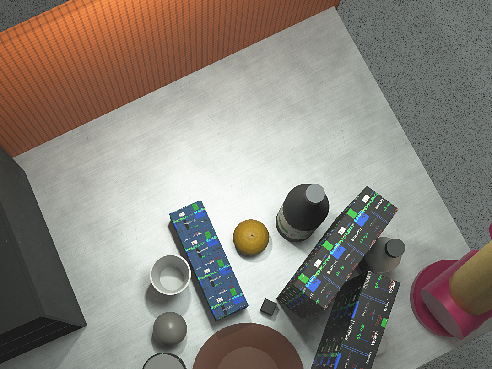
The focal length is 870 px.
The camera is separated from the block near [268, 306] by 1.61 m.
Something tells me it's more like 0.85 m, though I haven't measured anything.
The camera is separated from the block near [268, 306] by 1.61 m.
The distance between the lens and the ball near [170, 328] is 1.56 m.
